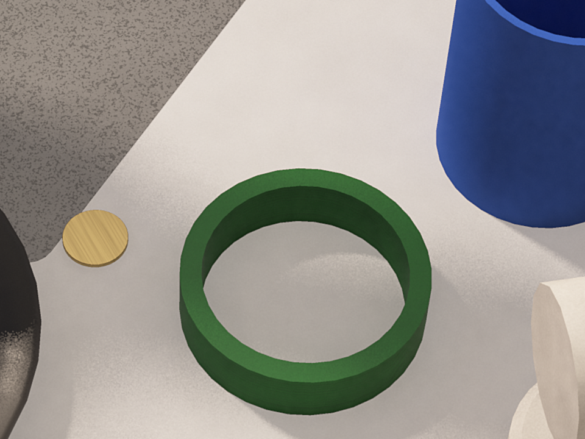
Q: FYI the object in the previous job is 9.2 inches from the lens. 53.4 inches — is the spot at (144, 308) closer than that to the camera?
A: Yes.
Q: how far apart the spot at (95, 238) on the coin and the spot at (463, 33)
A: 6.3 inches.
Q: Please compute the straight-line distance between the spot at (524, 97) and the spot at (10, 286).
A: 7.8 inches.
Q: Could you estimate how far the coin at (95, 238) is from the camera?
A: 35.8 inches.
